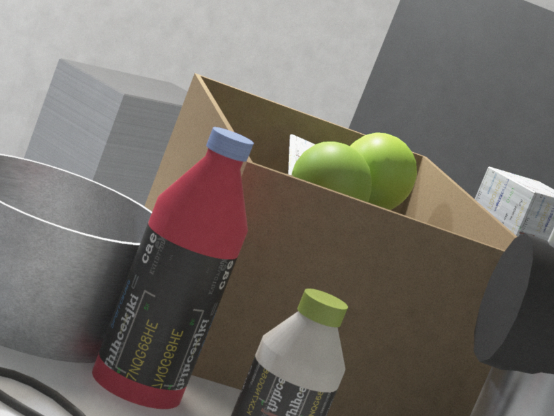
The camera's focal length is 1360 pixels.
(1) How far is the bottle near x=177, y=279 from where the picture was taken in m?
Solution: 0.925 m
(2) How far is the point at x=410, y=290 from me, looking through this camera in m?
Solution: 1.051 m
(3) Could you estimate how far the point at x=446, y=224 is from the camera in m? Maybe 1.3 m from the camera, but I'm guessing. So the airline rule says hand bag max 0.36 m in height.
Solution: 1.297 m
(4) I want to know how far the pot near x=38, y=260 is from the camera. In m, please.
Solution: 0.938 m
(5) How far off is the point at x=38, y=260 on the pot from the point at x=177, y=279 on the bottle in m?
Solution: 0.098 m
